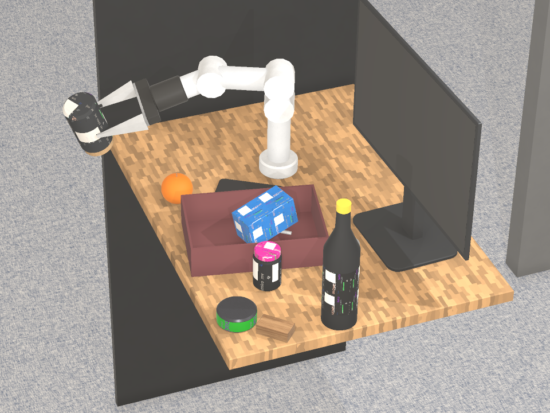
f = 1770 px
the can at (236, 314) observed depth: 3.7 meters
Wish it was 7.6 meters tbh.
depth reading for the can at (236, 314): 3.7 meters
